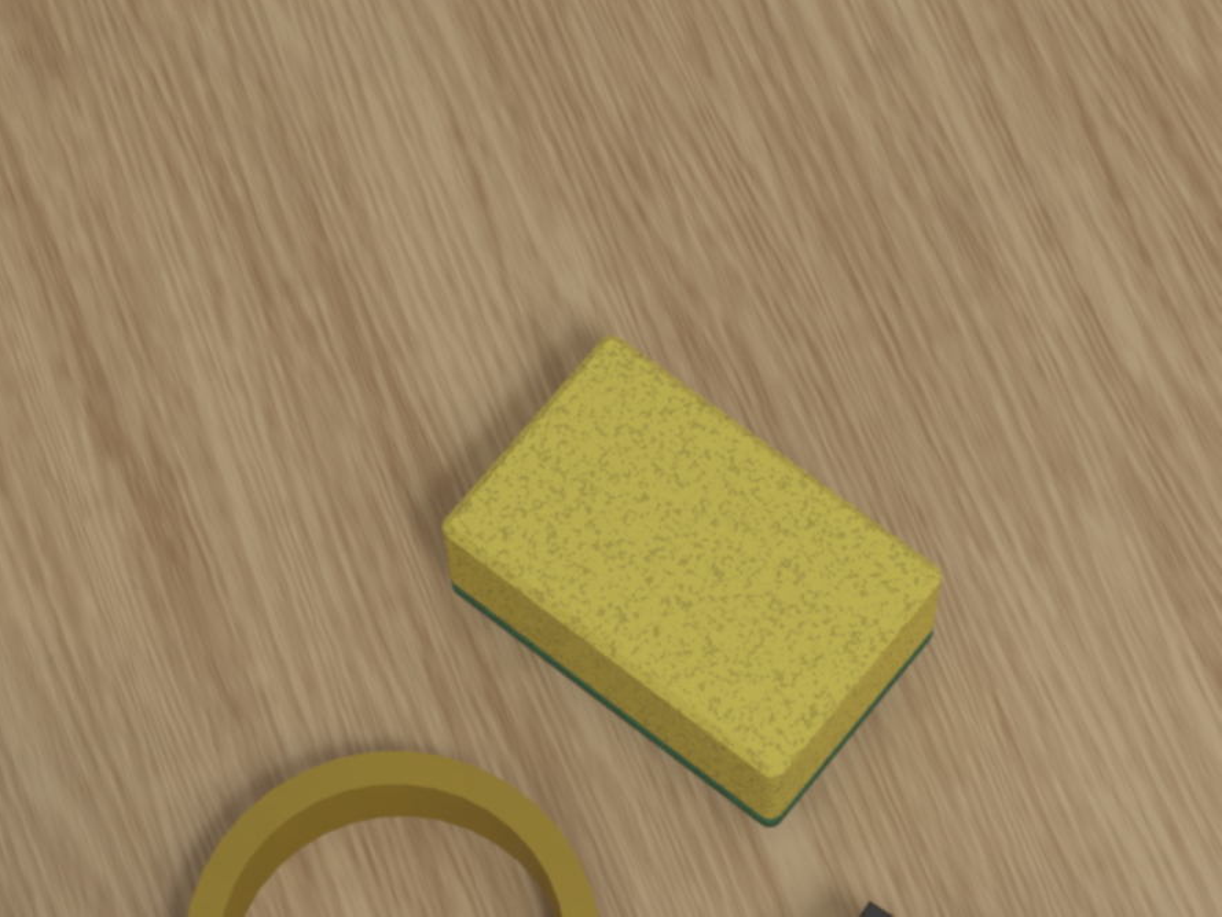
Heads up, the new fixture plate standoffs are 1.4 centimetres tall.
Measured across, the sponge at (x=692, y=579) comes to 6.9 centimetres.
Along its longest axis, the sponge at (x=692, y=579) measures 10 centimetres.
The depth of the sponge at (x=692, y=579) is 90.7 centimetres.
